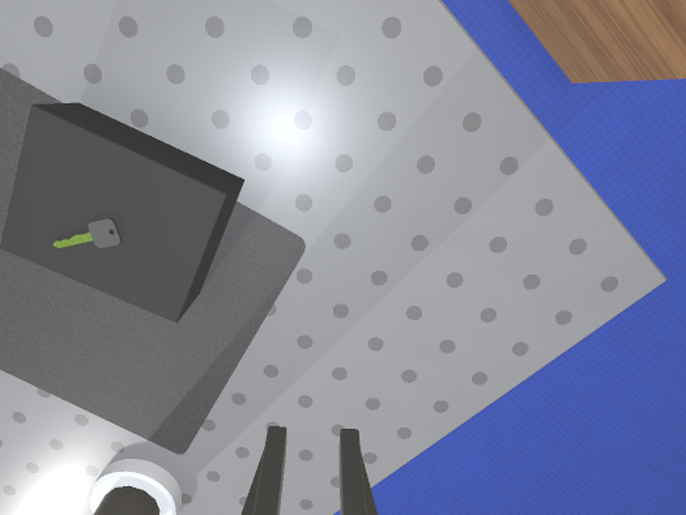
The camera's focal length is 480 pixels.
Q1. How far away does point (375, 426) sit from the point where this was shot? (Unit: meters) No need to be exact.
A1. 0.46 m.

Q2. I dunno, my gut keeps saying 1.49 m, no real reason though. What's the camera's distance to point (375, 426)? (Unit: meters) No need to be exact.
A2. 0.46 m.

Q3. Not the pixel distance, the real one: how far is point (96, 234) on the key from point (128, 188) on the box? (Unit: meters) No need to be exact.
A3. 0.04 m.

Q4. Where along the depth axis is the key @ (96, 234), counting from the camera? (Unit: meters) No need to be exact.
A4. 0.33 m.

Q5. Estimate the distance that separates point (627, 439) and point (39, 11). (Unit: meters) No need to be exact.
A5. 1.49 m.

